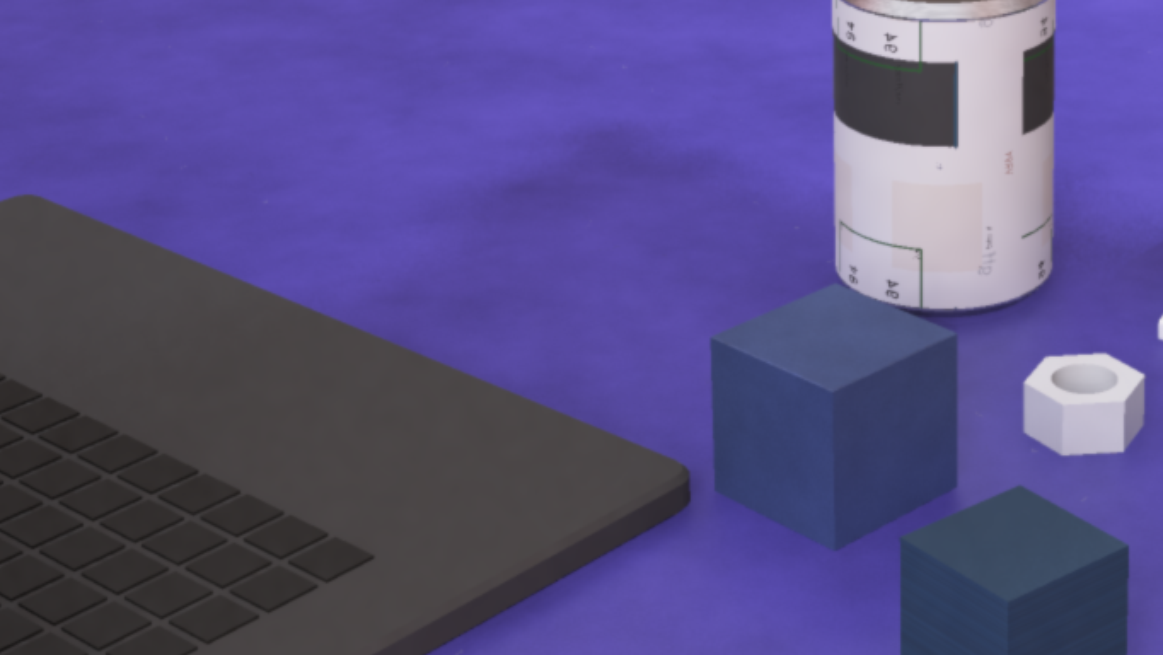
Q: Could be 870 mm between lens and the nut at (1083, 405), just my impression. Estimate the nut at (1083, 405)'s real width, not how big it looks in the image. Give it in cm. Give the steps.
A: Depth ≈ 82.1 cm
Edges: (1024, 404), (1143, 404)
Size in pixels = 1143 − 1024 = 119 px
Focal length ≈ 2740 px
Physical size = depth × size in pixels ÷ focal length = 82.1 × 119 ÷ 2740 = 3.6 cm
